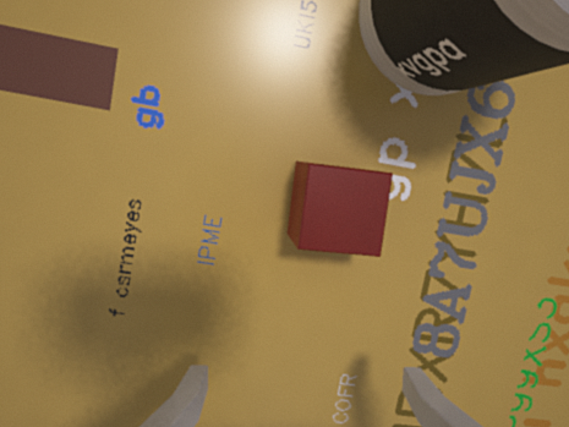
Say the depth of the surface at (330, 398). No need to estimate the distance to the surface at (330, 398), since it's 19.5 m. I think there's been a mix-up: it looks like 19.5 cm, not 19.5 m.
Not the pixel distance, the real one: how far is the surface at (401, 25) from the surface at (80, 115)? 11.9 cm
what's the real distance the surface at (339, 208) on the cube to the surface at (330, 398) 9.3 cm
